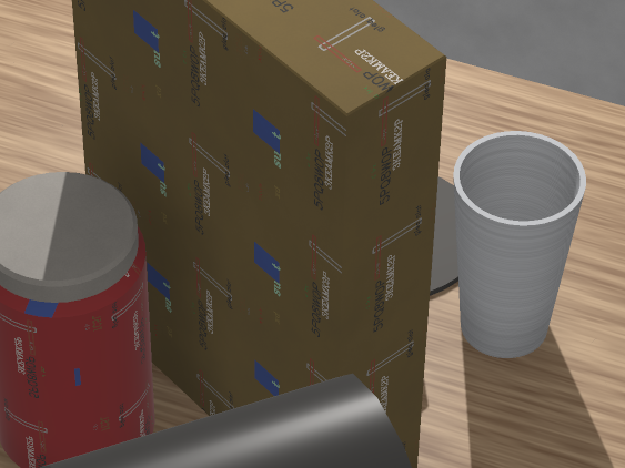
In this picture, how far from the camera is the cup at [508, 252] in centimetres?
About 125.5 cm.

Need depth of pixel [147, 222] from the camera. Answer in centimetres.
About 124 cm.

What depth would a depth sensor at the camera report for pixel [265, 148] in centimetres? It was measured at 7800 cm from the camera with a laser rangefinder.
That 7800 cm doesn't fit this picture. I'd estimate 110.4 cm.

